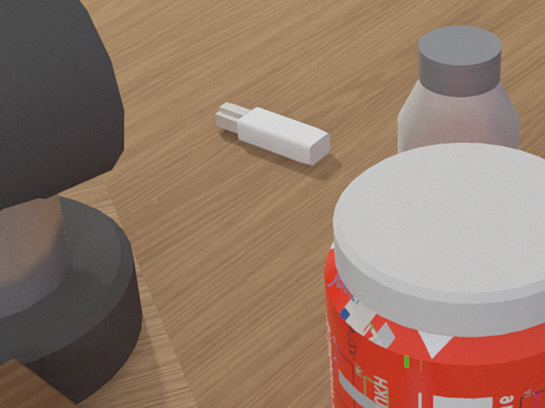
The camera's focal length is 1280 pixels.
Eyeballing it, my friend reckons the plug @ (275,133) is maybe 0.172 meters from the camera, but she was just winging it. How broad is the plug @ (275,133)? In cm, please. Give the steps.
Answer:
Depth ≈ 58.7 cm
Edge pixels: (266, 149), (278, 115)
Apparent size = √((278 − 266)² + (149 − 115)²) = 36 px
Real size = depth × apparent size / focal length = 58.7 × 36 / 1280 = 1.7 cm
